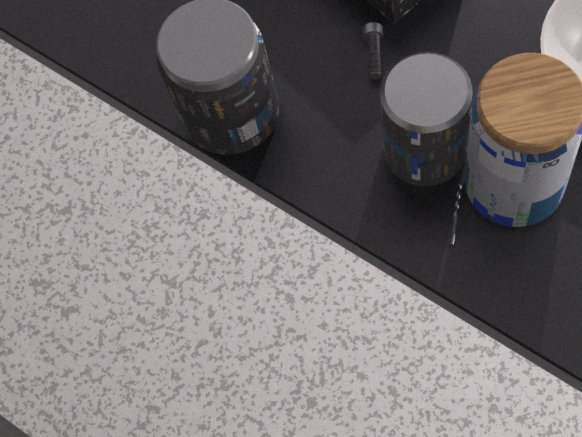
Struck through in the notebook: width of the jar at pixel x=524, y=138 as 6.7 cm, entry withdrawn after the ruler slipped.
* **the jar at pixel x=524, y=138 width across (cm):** 8.4
